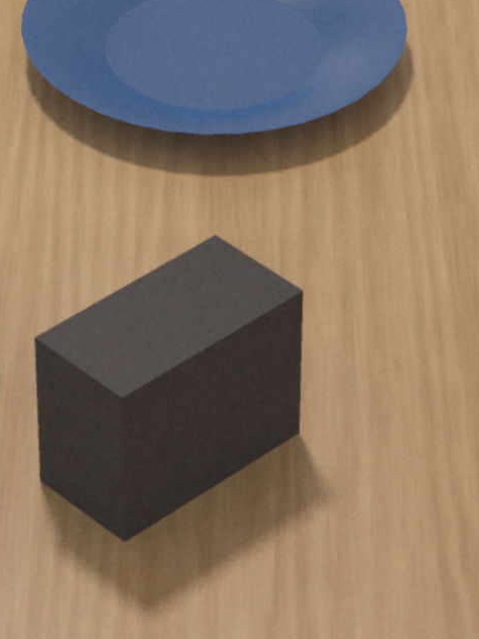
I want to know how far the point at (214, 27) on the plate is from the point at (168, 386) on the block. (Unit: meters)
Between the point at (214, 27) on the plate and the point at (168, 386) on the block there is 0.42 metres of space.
Measured in 3D, the distance from the point at (214, 27) on the plate to the point at (168, 386) on the block is 0.42 metres.
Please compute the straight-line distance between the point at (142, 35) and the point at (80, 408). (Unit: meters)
The straight-line distance between the point at (142, 35) and the point at (80, 408) is 0.41 metres.
